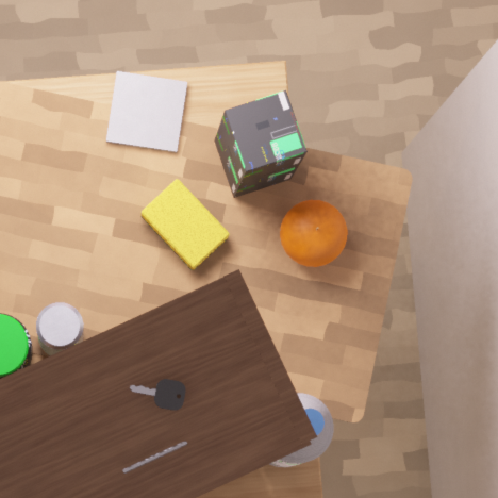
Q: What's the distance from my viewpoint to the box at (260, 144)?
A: Its depth is about 7.8 ft.
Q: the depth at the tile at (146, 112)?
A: The tile at (146, 112) sits about 8.4 ft away.
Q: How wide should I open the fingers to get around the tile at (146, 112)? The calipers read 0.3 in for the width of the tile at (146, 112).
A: It looks closer to 0.3 ft, so I'd double-check that 0.3 in.
